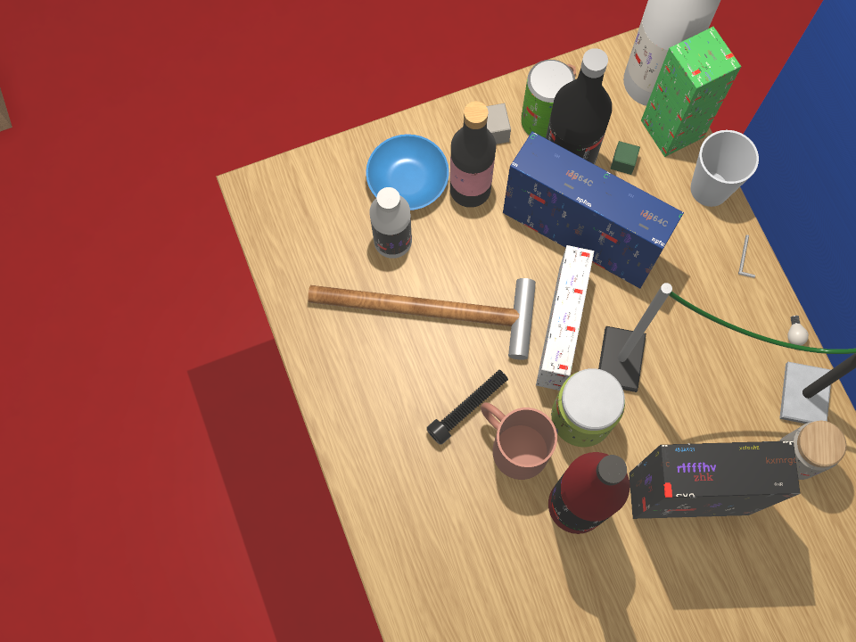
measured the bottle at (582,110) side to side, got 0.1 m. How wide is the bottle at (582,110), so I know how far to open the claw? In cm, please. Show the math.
Physical span ≈ 10.0 cm (as stated)
So the width is 10.0 cm.
